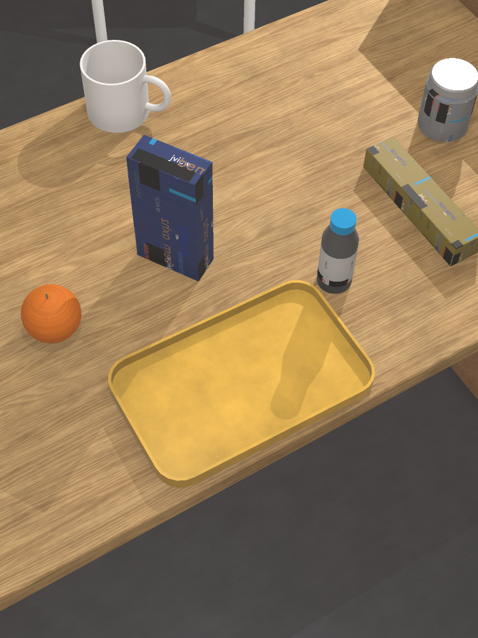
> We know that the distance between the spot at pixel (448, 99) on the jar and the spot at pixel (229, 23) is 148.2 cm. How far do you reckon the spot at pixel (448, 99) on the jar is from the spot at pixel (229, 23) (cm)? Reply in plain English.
As the crow flies, the spot at pixel (448, 99) on the jar to the spot at pixel (229, 23) is 148.2 cm.
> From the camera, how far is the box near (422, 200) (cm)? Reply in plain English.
The scene depth at the box near (422, 200) is 130.5 cm.
